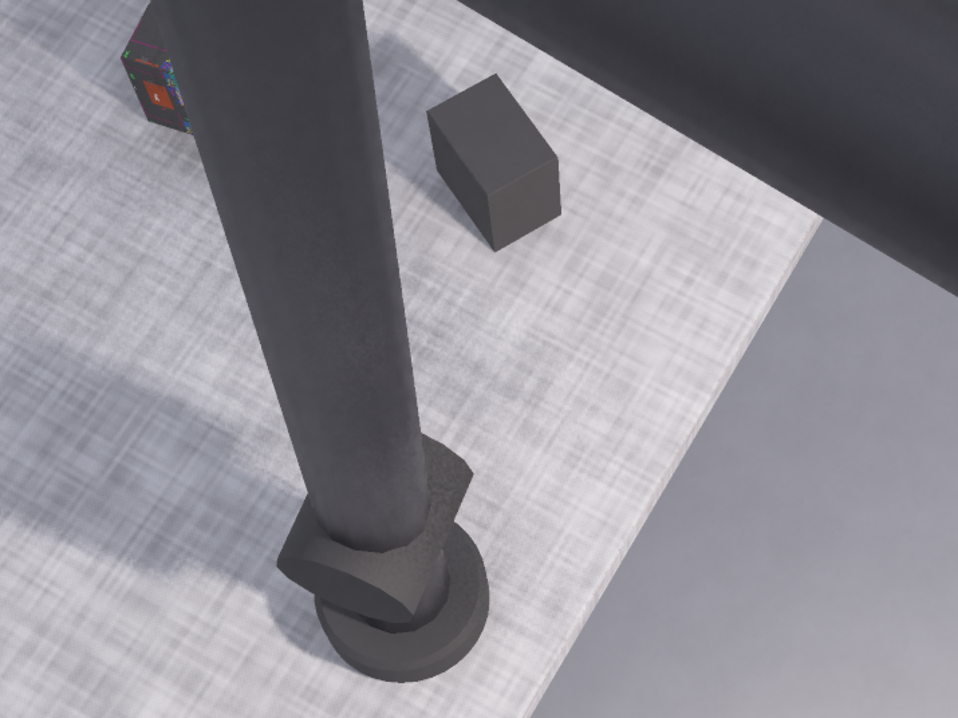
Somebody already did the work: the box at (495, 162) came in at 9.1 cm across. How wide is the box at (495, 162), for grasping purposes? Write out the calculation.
Actual size = 9.1 cm (from the question)
No estimate is needed, so the answer is 9.1 cm.
